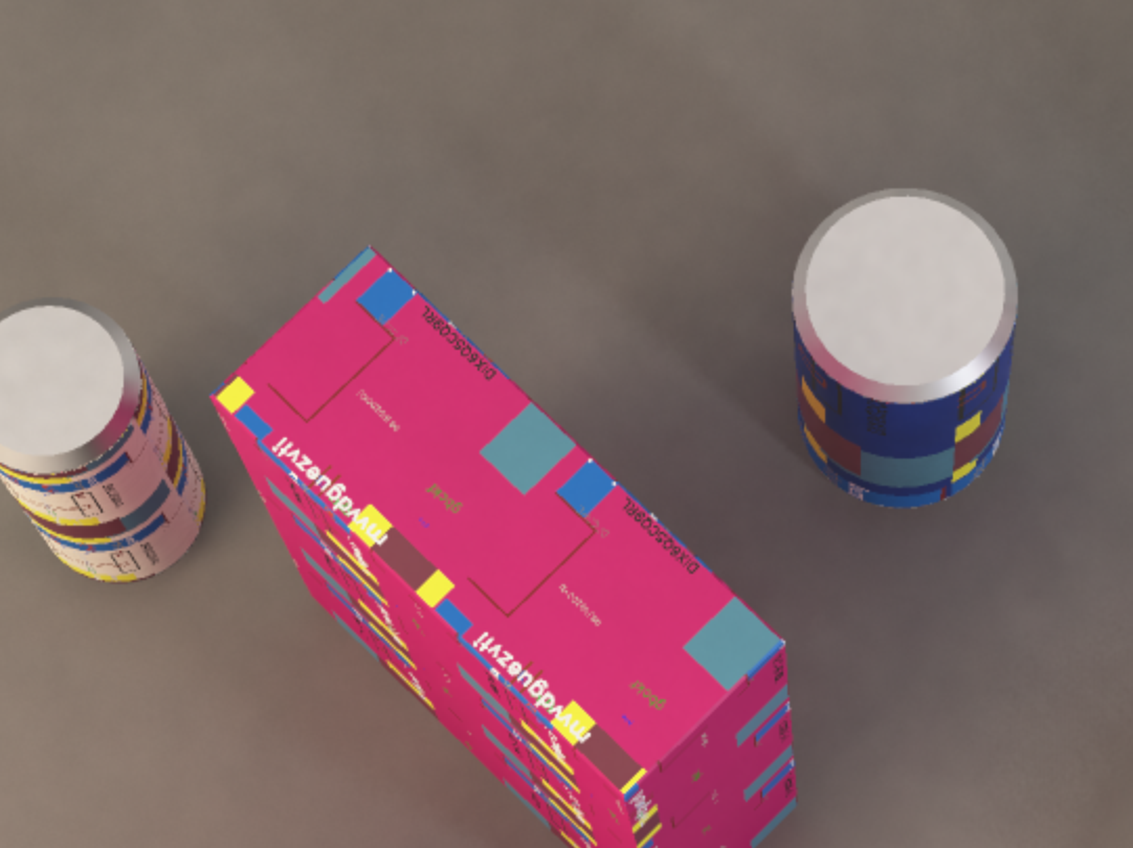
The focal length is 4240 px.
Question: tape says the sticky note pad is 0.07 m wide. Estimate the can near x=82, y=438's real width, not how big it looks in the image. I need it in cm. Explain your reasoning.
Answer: Depth: about 122.1 cm
Endpoints: (11, 489), (157, 391)
Apparent size = sqrt((157 - 11)^2 + (489 - 391)^2) = 176 px
Actual size = depth * apparent size / focal length = 122.1 * 176 / 4240 = 5.1 cm
